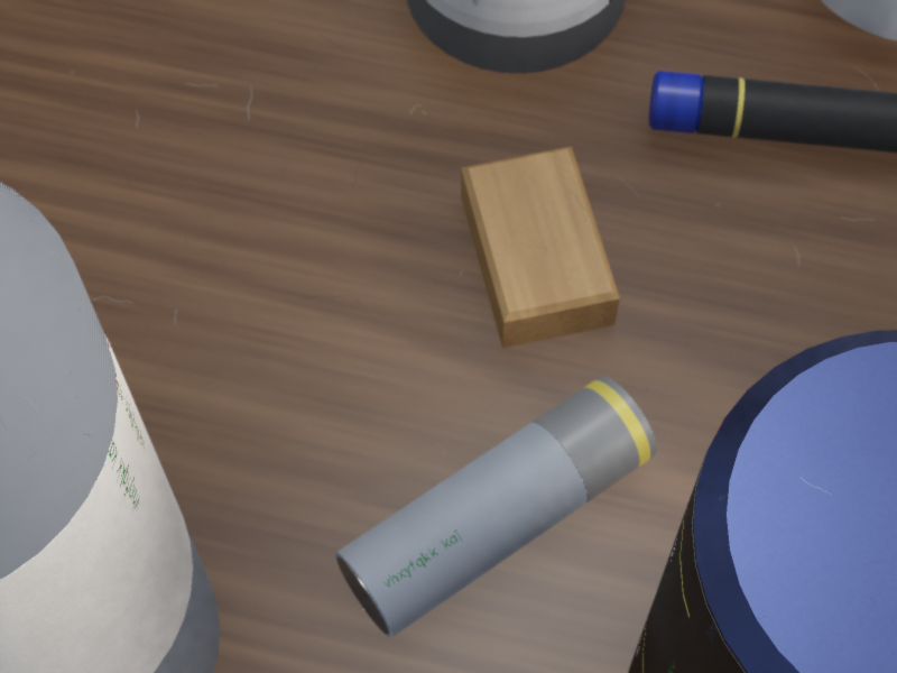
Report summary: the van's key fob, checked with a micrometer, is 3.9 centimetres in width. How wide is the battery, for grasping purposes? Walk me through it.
Distance ≈ 33.3 cm
Endpoints: (471, 462), (525, 544)
Span in pixels = √((525 − 471)² + (544 − 462)²) = 98 px
Focal length ≈ 1590 px
Actual span = distance × span in pixels ÷ focal length = 33.3 × 98 ÷ 1590 = 2.1 cm
